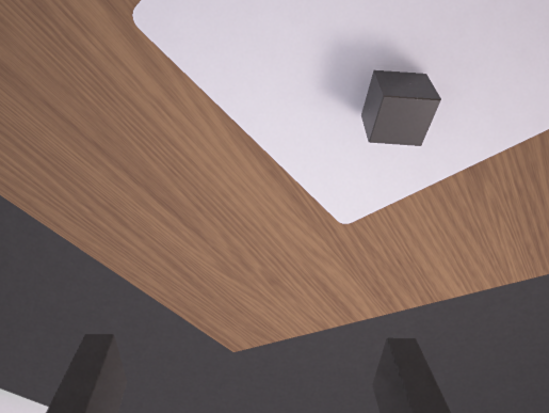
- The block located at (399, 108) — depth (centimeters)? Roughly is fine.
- Maybe 36 cm.
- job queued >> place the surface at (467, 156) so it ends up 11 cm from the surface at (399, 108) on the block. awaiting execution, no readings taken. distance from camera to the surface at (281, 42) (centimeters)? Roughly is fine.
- 37 cm.
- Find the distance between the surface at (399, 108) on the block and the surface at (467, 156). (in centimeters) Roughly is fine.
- approx 15 cm
